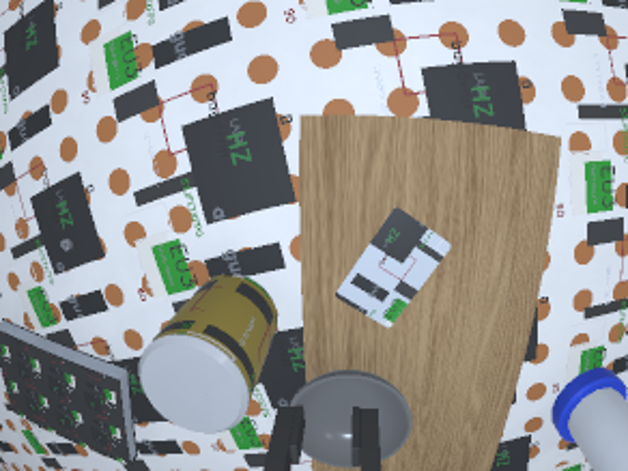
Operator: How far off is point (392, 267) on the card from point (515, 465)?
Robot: approx. 28.7 centimeters
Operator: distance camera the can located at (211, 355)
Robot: approx. 20.1 centimeters
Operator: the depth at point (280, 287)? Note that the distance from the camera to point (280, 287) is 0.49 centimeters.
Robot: That 0.49 centimeters doesn't fit this picture. I'd estimate 30.5 centimeters.
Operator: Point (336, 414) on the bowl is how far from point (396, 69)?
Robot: approx. 29.5 centimeters
